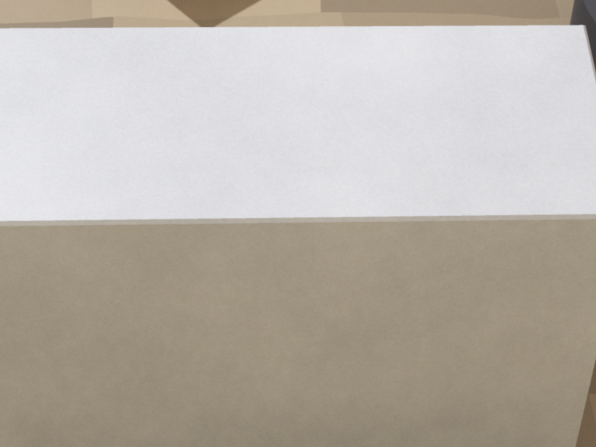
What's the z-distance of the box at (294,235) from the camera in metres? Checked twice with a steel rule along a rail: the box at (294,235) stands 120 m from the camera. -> Roughly 0.489 m. The 120 m figure must have the wrong number or unit.
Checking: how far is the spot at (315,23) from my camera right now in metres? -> 0.661 m
